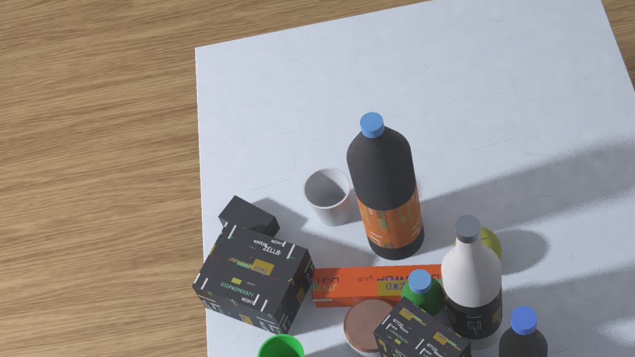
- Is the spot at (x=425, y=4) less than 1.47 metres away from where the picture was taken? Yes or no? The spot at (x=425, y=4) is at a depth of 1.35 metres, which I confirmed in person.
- yes
